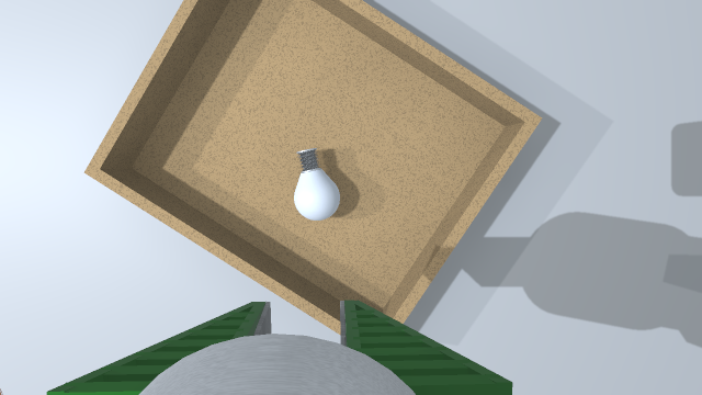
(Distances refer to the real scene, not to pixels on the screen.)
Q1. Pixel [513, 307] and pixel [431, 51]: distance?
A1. About 15.7 centimeters.

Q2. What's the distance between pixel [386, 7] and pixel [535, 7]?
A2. Approximately 8.4 centimeters.

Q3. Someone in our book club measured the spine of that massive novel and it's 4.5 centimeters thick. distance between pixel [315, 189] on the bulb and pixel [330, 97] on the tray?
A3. Estimated: 5.7 centimeters.

